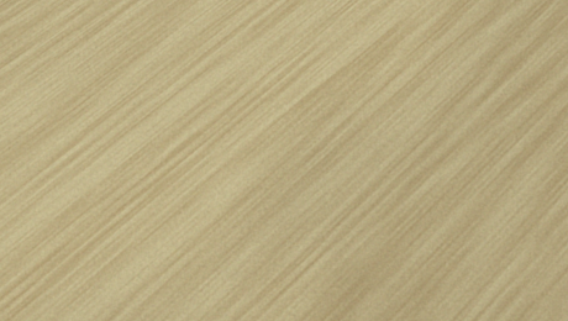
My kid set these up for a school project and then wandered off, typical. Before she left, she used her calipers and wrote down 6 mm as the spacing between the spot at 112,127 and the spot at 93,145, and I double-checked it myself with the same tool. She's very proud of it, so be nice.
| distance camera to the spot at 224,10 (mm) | 178 |
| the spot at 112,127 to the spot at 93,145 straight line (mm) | 6 |
